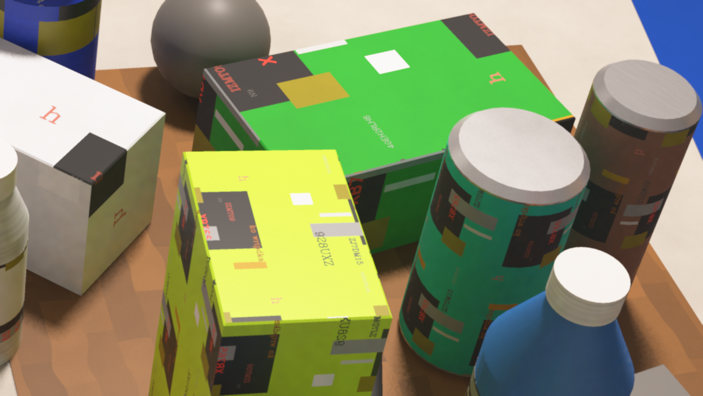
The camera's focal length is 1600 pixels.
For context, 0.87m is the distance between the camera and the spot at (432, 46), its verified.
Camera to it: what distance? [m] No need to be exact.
0.87m

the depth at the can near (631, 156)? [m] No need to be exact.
approximately 0.75m

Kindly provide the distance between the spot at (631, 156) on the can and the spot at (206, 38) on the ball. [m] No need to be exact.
approximately 0.24m

